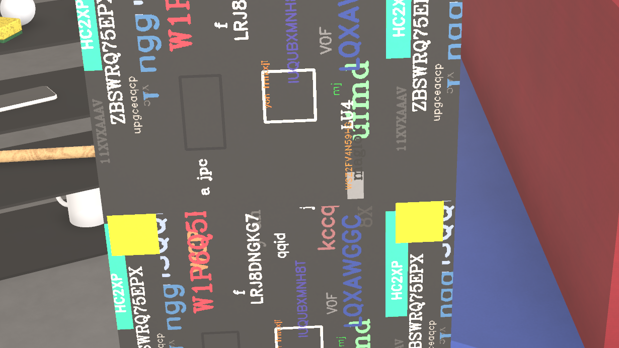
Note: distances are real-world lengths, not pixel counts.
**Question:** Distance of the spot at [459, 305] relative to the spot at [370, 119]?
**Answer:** 14.6 cm.

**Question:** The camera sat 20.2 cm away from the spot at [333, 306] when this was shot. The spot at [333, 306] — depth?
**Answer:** 20.2 cm.

